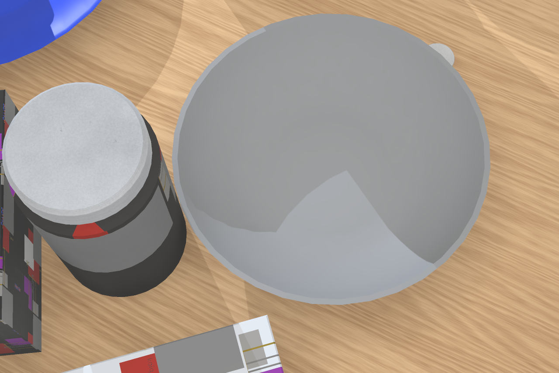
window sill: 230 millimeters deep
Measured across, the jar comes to 67 millimeters.
